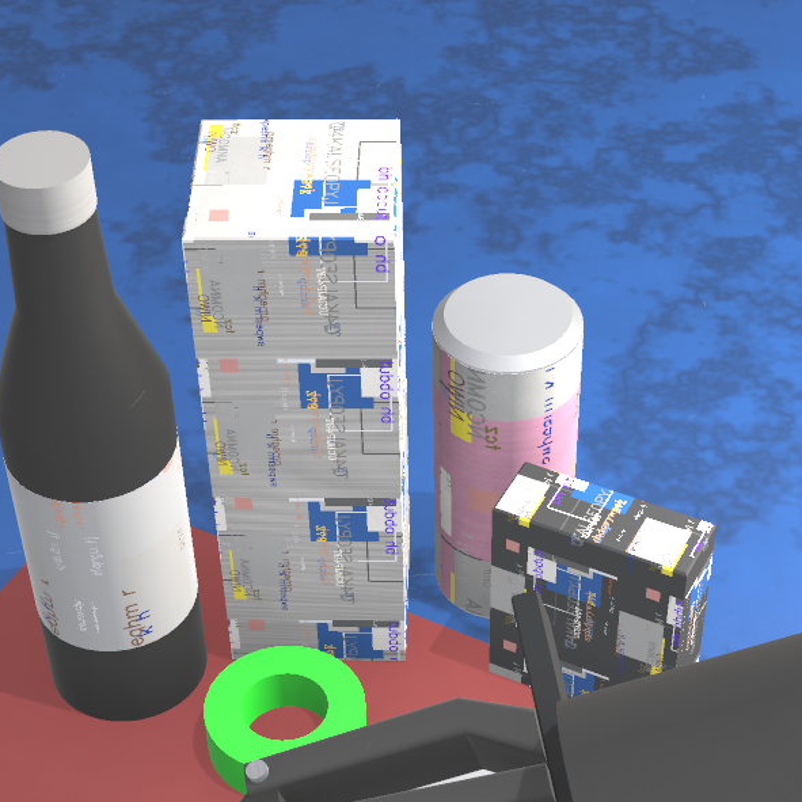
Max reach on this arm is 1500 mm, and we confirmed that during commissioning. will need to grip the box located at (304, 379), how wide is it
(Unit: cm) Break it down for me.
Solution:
Depth: about 68.7 cm
Opposite edges: (199, 392), (405, 387)
Size in the image = sqrt((405 - 199)^2 + (392 - 387)^2) = 206 px
Focal length: about 2050 px
True size = depth * size in the image / focal length = 68.7 * 206 / 2050 = 6.9 cm
